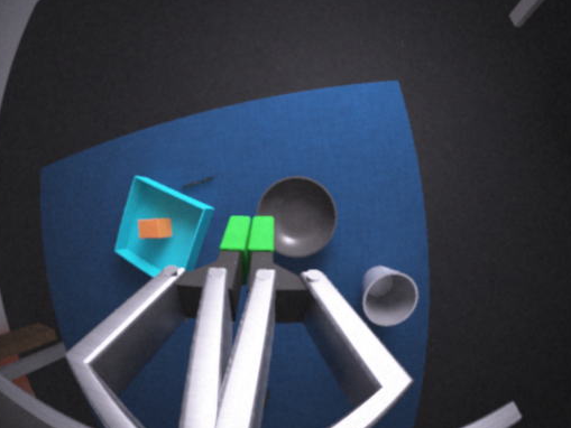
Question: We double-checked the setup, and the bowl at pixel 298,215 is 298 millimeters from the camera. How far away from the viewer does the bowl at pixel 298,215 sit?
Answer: Along the camera's viewing axis, the bowl at pixel 298,215 is 298 millimeters out.

